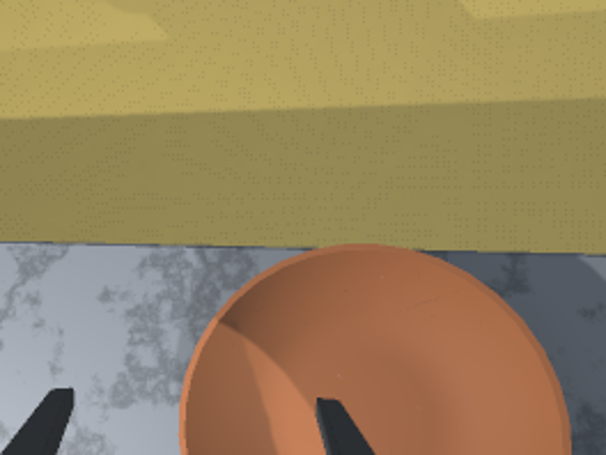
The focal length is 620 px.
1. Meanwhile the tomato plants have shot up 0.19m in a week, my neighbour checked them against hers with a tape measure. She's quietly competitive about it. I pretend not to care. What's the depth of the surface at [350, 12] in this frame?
1.089m
